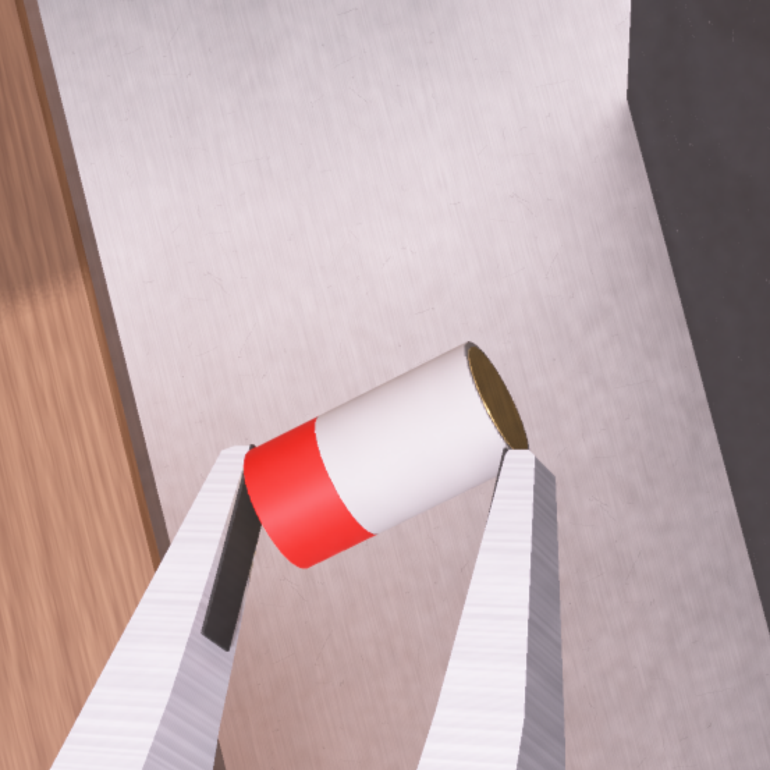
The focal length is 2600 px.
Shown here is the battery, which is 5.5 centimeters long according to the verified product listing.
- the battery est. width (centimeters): 2.6
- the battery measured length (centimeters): 5.5
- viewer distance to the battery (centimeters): 50.6
